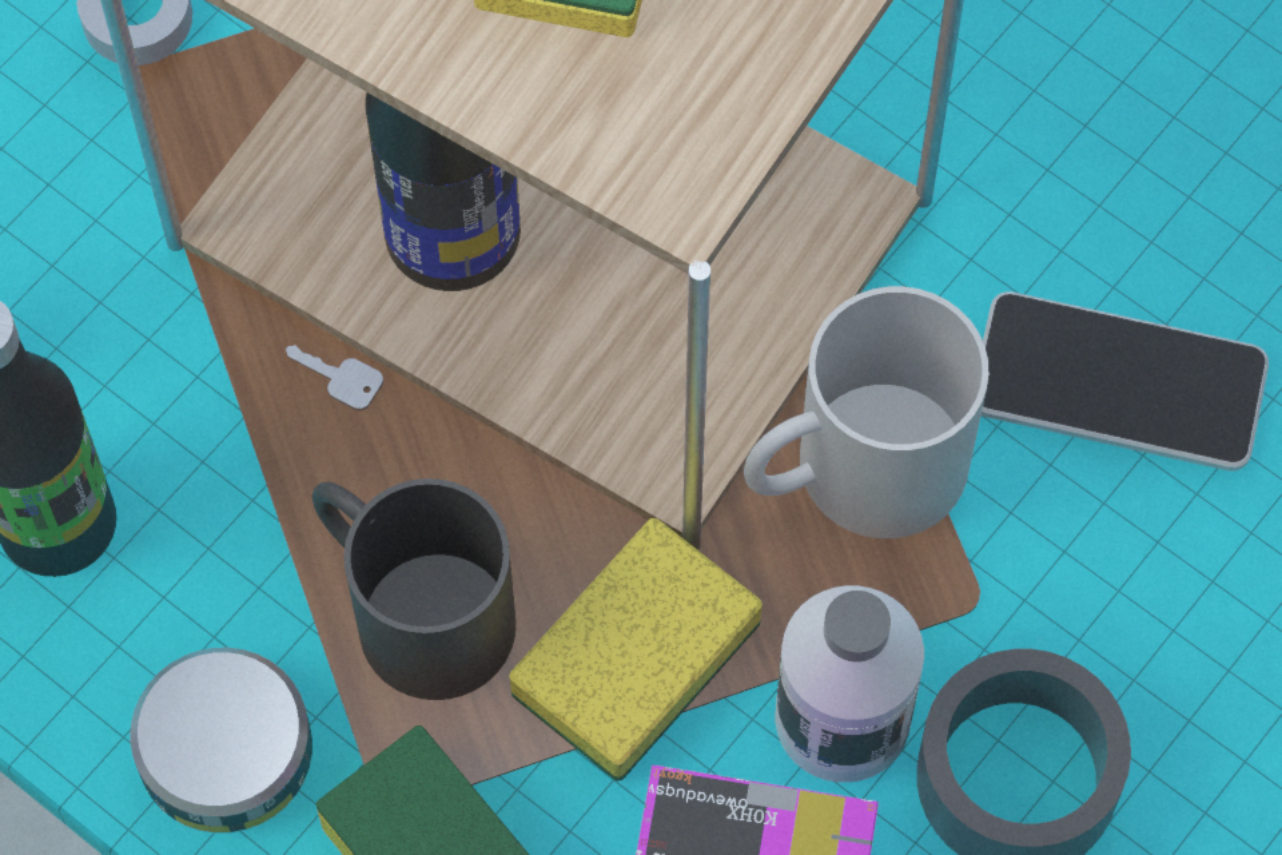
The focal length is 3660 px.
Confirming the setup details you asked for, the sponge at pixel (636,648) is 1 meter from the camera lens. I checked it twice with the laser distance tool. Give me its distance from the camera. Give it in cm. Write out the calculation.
Distance ≈ 100.0 cm (as stated)
Answer: 100.0 cm
